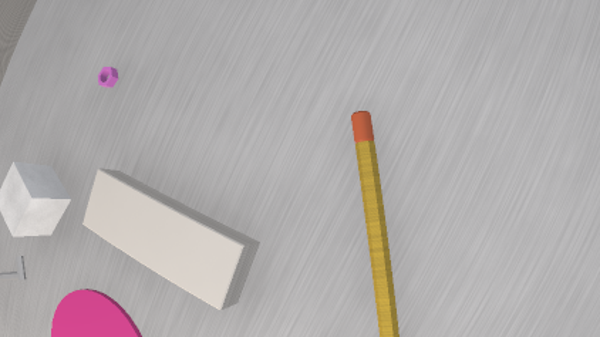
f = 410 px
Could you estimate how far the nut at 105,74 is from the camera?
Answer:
Depth: 10.1 inches.
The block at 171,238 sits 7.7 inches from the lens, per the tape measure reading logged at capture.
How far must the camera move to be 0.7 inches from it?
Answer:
Going by the figure you gave, it's 7 inches.
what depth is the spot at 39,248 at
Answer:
10.1 inches from the camera.
